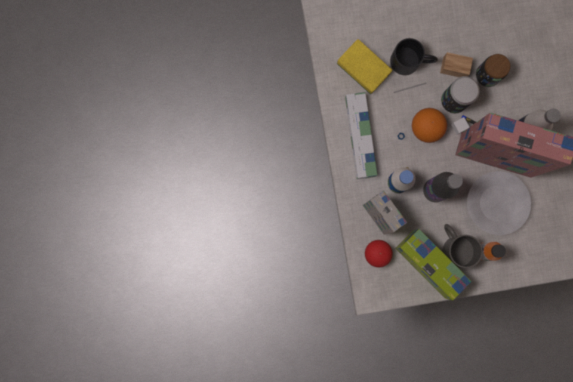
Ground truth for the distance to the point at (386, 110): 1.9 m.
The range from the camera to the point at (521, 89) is 1.91 m.
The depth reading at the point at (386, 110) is 1.9 m.
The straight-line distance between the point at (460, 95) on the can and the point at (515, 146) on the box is 0.21 m.
